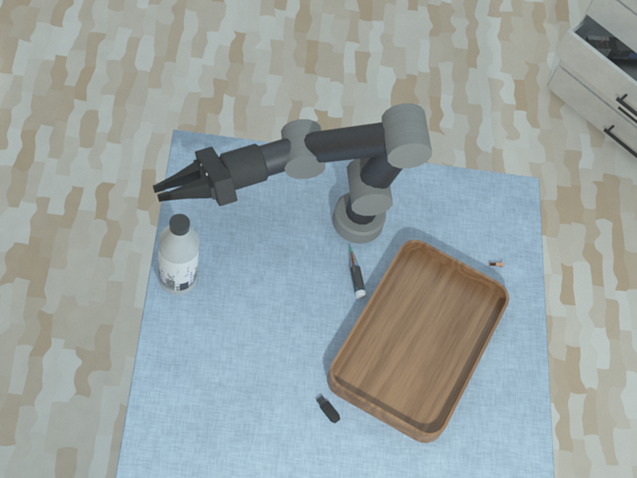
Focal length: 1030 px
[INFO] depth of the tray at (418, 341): 5.4 ft
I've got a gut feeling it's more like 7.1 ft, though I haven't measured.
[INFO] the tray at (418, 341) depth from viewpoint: 5.4 ft
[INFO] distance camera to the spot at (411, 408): 5.2 ft
